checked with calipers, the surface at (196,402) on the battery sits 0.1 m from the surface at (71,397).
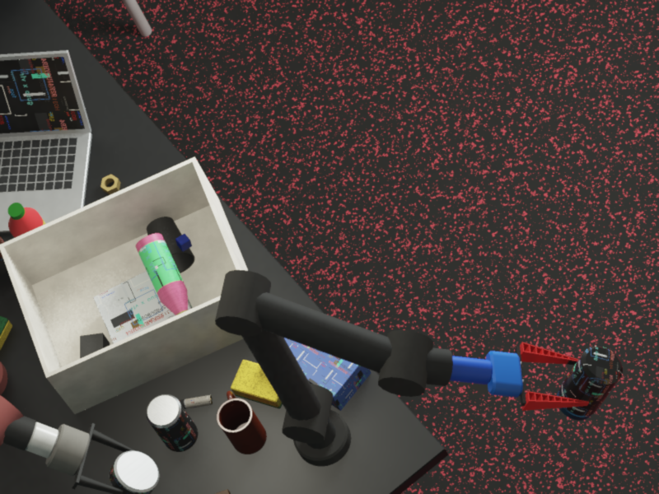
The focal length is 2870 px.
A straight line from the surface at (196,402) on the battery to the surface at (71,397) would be 0.1 m long.
